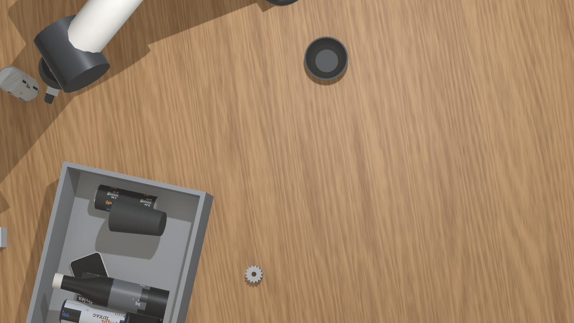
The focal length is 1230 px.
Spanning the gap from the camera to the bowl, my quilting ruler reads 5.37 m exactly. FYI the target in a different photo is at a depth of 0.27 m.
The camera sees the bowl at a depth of 5.37 m.
